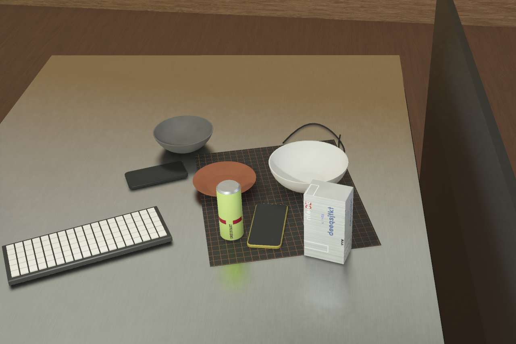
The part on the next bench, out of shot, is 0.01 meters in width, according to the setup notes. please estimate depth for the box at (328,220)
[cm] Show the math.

Real size ≈ 10.0 cm
Edges: (304, 220), (351, 222)
Apparent size = √((351 − 304)² + (222 − 220)²) = 47 px
Focal length ≈ 740 px
Distance from the camera = focal length × real size ÷ apparent size = 740 × 10.0 ÷ 47 = 157.4 cm
